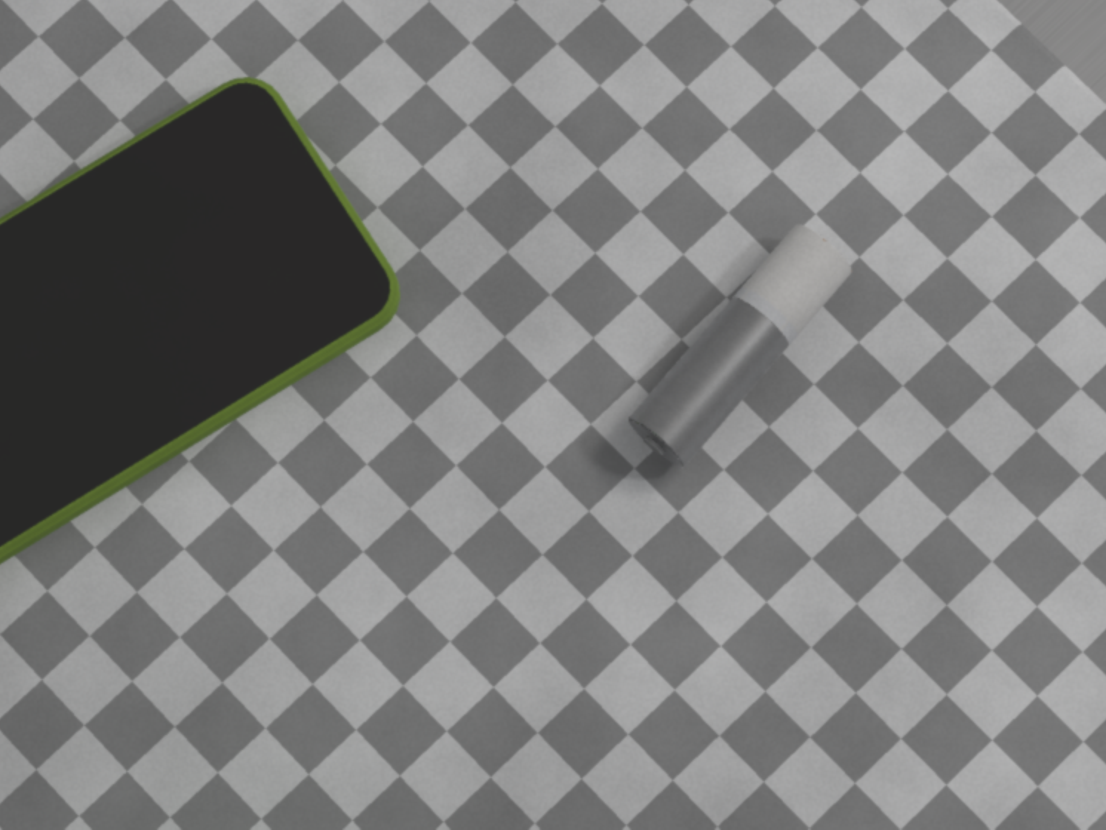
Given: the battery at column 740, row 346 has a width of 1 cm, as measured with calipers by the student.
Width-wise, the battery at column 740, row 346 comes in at 1 cm.
